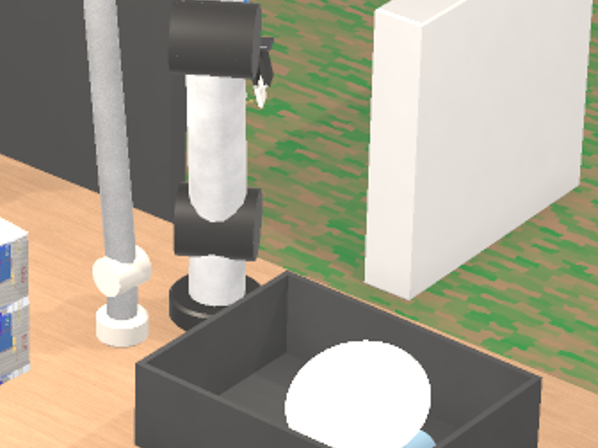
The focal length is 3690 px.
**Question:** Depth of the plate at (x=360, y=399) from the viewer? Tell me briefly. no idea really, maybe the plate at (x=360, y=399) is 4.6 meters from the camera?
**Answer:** Estimated at 4.5 meters.

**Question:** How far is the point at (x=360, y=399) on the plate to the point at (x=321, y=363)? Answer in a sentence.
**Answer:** That's roughly 0.07 meters.

